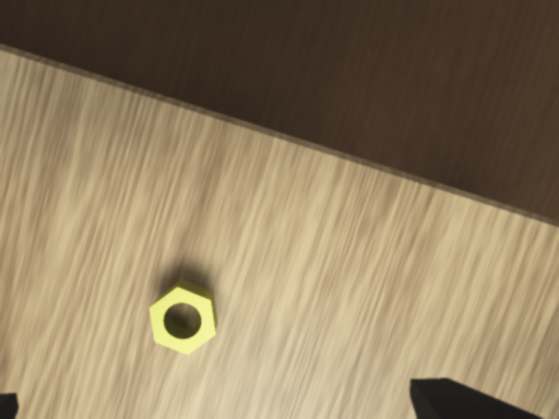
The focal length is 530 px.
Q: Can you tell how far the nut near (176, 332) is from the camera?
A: 17.4 cm
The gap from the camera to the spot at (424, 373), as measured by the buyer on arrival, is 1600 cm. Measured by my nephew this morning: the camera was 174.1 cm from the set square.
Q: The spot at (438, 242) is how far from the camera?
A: 17.7 cm
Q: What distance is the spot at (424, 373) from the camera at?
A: It looks closer to 18.3 cm, so I'd double-check that 1600 cm.
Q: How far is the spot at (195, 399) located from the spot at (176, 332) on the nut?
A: 2.8 cm
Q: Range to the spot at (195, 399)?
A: 18.3 cm
